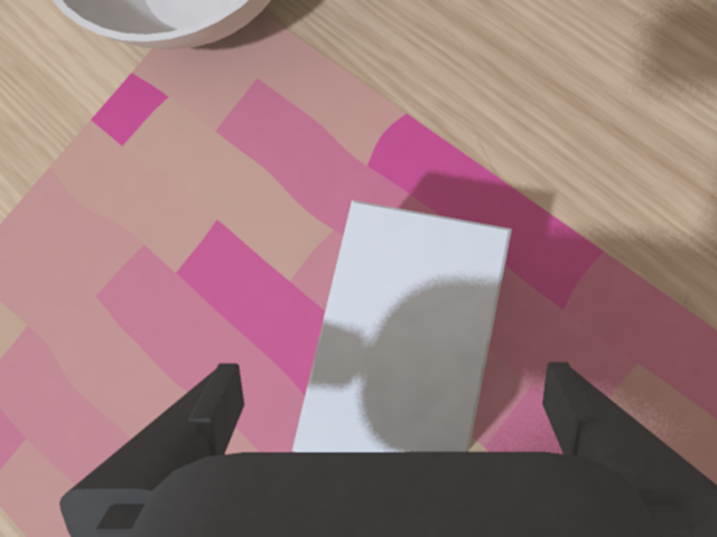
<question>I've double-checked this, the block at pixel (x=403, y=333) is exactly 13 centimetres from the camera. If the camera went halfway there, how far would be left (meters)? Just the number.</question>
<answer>0.065</answer>
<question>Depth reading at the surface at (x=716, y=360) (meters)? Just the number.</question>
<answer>0.155</answer>
